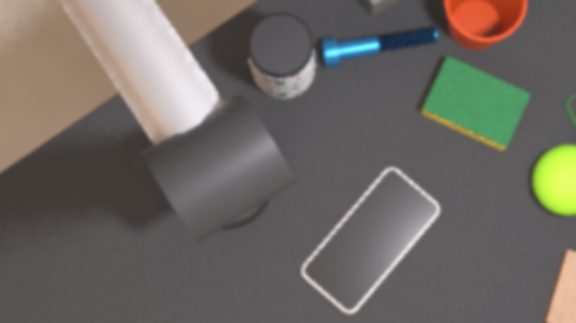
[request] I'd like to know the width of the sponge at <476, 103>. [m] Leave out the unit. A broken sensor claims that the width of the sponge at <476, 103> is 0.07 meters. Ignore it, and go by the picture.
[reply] 0.06
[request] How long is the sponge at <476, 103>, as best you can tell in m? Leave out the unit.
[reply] 0.09
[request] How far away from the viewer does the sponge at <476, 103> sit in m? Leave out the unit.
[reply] 1.5
